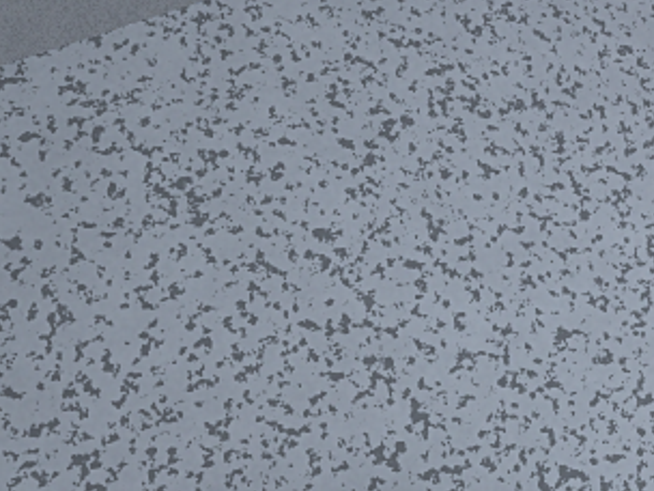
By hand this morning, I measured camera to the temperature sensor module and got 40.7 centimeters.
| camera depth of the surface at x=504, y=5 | 69.3 centimeters |
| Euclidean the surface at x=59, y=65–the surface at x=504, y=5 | 42.9 centimeters |
